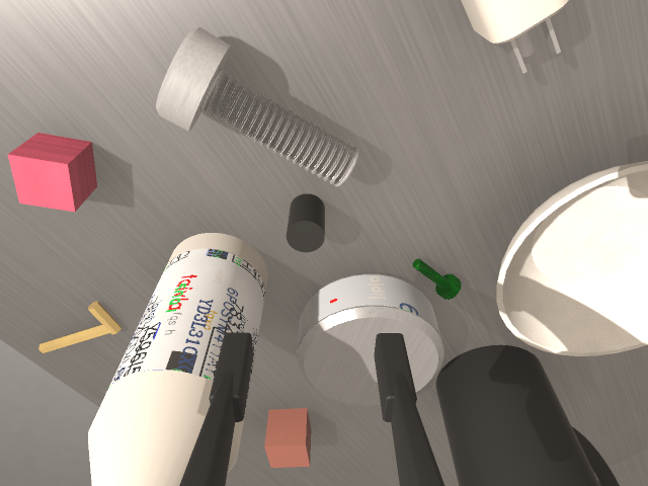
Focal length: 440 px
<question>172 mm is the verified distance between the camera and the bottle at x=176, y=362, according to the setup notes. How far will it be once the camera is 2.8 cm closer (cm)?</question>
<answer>14.4 cm.</answer>
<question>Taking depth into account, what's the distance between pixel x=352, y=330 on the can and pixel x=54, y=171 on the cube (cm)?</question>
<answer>~16.1 cm.</answer>
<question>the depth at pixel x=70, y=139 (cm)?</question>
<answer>~21.2 cm.</answer>
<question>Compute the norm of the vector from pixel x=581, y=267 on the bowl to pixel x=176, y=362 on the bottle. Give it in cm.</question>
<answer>~22 cm.</answer>
